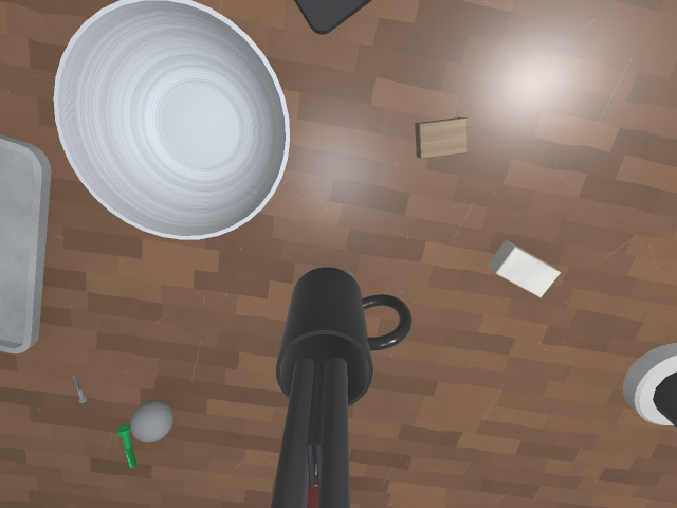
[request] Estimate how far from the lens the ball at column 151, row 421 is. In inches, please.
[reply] 14.9
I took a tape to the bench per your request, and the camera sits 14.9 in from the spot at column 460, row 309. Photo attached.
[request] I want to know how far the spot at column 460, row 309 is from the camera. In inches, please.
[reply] 14.9
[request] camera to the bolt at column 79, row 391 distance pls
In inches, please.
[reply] 15.7
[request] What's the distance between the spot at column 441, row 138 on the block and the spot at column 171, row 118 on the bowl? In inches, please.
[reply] 8.5
